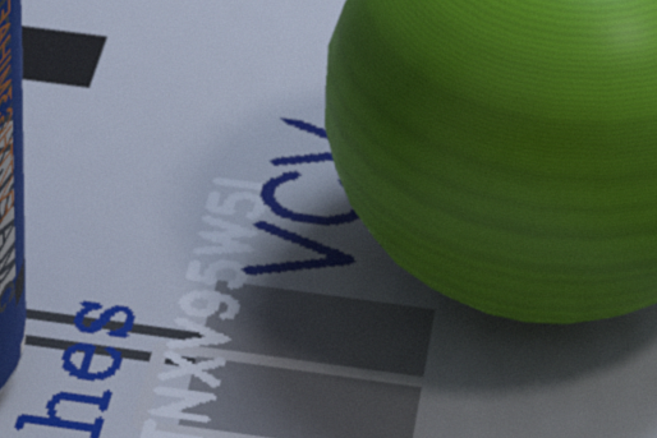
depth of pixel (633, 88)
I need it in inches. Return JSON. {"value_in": 17.7}
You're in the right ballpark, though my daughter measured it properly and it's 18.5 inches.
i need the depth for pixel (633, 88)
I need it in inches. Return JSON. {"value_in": 18.5}
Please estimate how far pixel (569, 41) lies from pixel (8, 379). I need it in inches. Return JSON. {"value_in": 4.3}
